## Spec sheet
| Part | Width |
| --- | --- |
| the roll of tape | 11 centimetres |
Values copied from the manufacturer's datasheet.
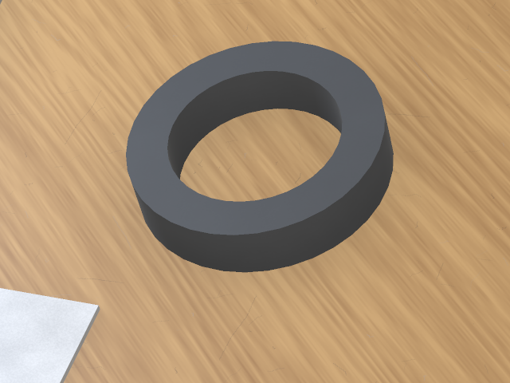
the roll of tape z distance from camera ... 96.2 centimetres
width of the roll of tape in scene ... 11 centimetres
